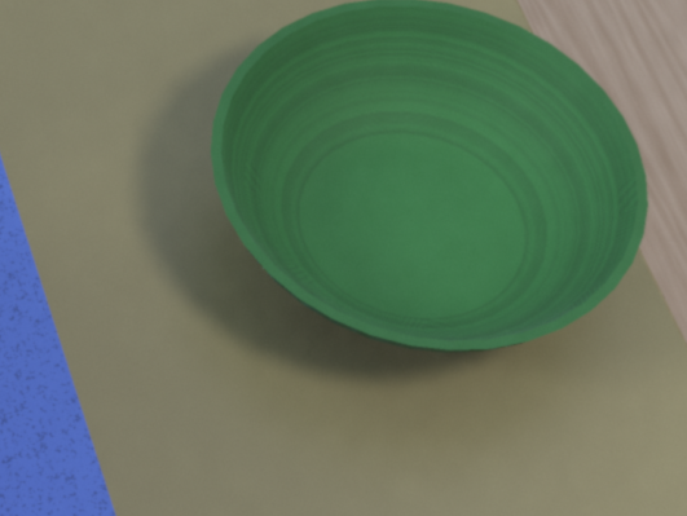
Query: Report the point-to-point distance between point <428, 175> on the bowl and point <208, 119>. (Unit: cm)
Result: 6.7 cm
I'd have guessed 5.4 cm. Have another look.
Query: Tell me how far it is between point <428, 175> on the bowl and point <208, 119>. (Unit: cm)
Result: 6.7 cm
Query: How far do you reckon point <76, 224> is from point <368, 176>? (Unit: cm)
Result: 8.7 cm
